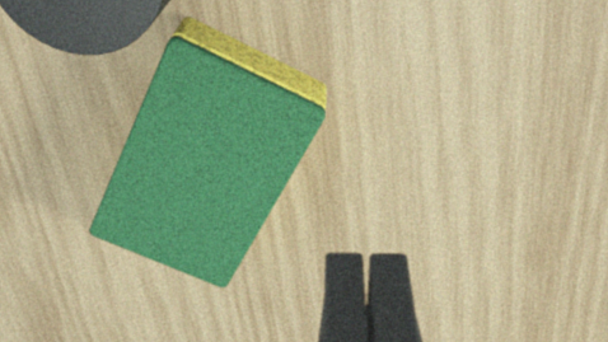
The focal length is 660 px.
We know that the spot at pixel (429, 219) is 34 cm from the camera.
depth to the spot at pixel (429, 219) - 34 cm
